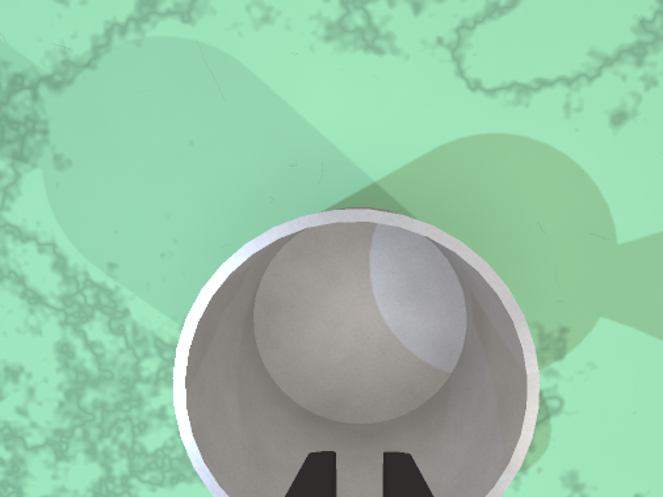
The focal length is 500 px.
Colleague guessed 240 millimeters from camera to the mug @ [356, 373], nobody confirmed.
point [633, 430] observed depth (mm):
198
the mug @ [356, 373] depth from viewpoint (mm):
200
